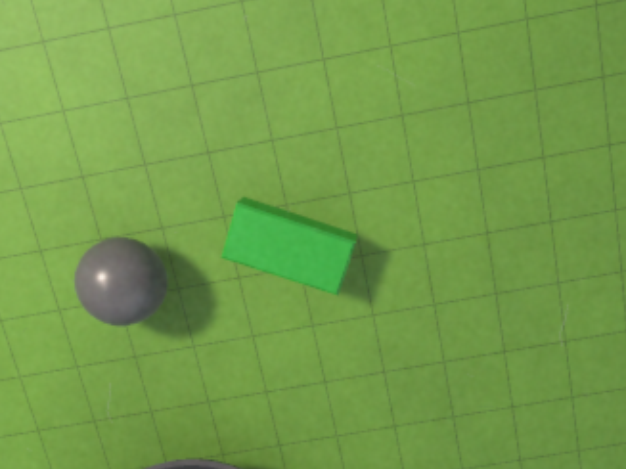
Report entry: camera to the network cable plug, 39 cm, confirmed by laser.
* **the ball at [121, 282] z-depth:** 33.5 cm
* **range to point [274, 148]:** 35.7 cm
